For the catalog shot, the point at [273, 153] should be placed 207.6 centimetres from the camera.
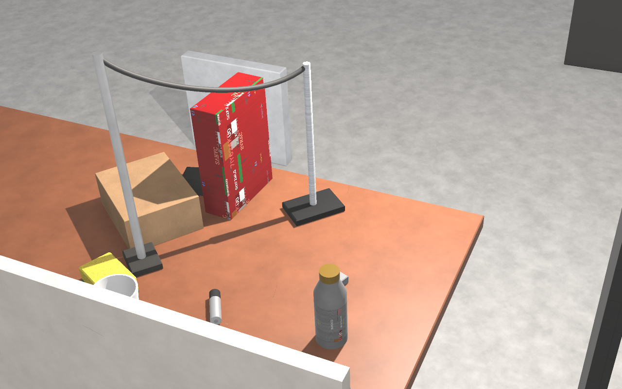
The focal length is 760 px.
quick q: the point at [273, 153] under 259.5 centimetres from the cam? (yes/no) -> no
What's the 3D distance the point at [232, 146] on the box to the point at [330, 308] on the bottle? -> around 39.9 centimetres
